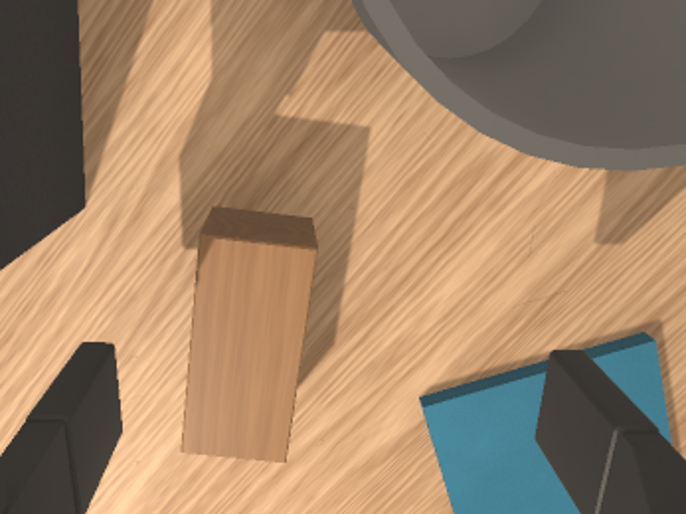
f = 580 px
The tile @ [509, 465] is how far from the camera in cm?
Roughly 21.1 centimetres.
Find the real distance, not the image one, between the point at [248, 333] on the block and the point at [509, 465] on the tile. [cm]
Close to 11.2 centimetres.
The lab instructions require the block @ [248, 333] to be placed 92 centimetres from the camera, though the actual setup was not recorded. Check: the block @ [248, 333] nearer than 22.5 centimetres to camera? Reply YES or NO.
YES
